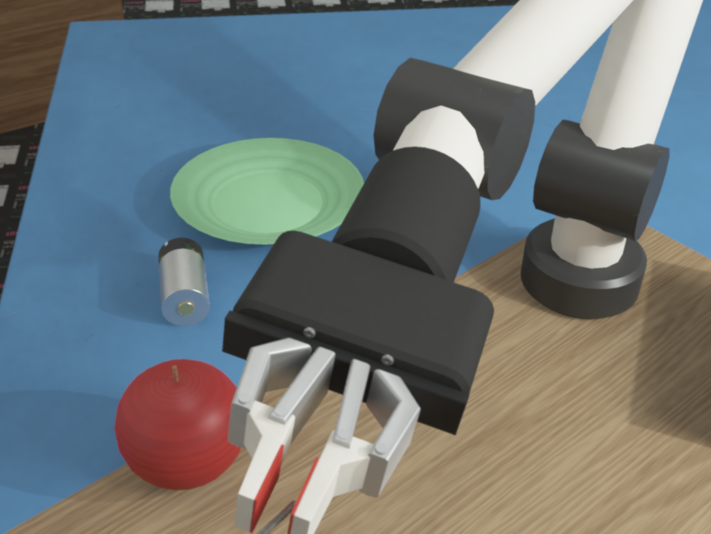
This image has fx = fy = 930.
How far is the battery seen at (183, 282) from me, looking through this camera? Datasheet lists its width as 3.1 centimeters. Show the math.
True size ≈ 3.1 cm (your figure)
Edges: (160, 283), (205, 280)
Apparent size = √((205 - 160)² + (283 - 280)²) = 45 px
Distance from the camera = focal length × true size / apparent size = 930 × 3.1 / 45 = 64.1 cm
